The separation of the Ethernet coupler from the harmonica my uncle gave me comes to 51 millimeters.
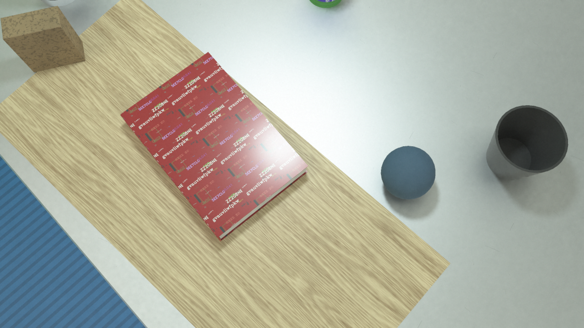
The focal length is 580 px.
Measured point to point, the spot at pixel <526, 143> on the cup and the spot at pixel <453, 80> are 128 millimeters apart.
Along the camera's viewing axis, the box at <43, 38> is 731 millimeters out.
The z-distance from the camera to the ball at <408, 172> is 683 millimeters.
